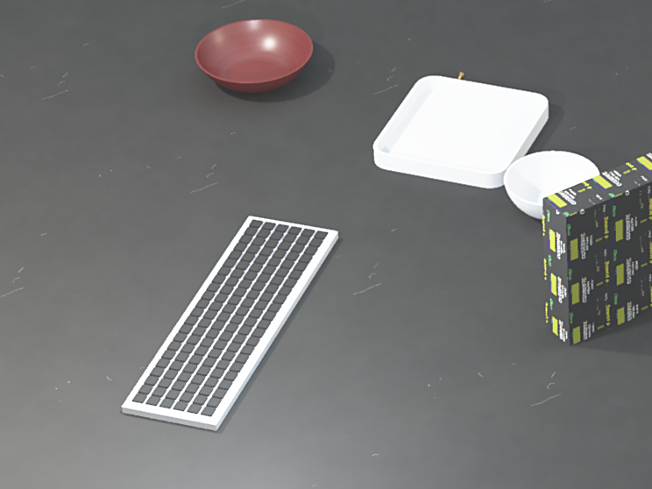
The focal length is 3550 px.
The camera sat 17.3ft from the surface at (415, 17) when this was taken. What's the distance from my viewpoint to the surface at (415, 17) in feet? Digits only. 17.3
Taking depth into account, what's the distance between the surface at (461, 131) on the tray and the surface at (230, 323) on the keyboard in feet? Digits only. 1.8
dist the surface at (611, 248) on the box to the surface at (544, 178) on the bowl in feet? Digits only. 1.1
